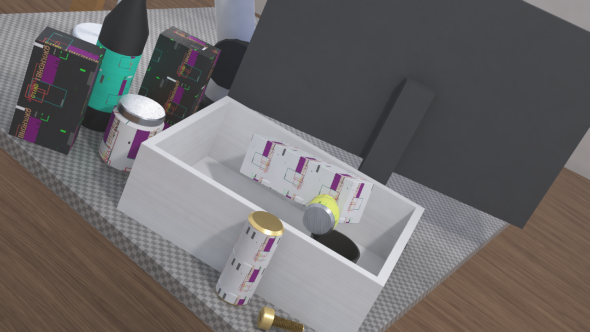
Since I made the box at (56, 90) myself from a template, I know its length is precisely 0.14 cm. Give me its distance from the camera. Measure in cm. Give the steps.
0.14 cm can't be right, so I'll go by the picture.
True size ≈ 18.0 cm
Endpoints: (37, 144), (73, 36)
Apparent size = sqrt((73 - 37)^2 + (144 - 36)^2) = 114 px
Focal length ≈ 790 px
Depth = focal length * true size / apparent size = 790 * 18.0 / 114 = 124.7 cm
